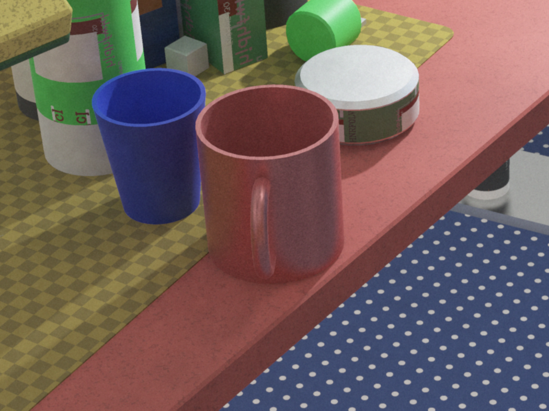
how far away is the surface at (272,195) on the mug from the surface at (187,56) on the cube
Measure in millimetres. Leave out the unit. 264
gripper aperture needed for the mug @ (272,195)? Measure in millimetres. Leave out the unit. 84
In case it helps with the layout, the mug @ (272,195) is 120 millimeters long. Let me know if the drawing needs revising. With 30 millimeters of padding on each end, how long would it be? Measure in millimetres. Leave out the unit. 180
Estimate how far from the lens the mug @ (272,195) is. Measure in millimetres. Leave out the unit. 966
